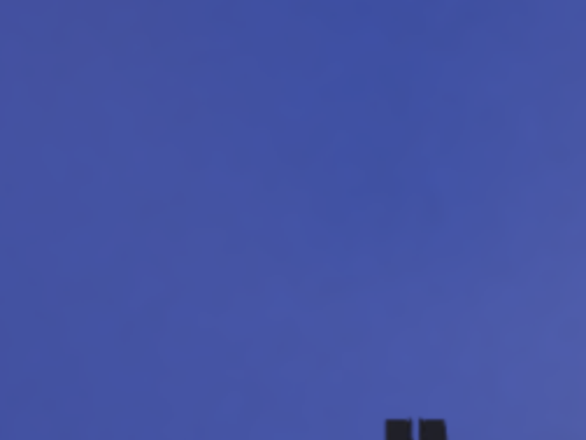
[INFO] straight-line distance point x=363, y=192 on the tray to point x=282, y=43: 3.4 cm
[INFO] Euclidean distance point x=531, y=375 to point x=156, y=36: 10.4 cm
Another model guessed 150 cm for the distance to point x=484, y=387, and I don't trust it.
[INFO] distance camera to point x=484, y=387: 20.4 cm
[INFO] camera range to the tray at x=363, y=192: 19.2 cm
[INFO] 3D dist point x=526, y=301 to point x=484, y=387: 2.2 cm
